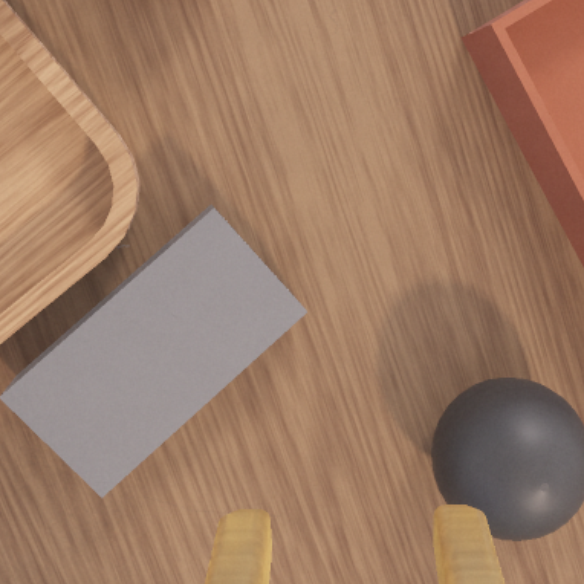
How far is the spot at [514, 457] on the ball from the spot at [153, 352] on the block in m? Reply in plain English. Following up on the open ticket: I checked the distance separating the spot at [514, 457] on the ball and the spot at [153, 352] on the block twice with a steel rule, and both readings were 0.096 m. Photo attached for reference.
That's given as 0.096 m.
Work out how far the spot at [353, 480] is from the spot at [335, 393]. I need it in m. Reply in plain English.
It comes to 0.028 m.
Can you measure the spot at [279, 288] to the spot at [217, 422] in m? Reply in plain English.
It comes to 0.05 m.
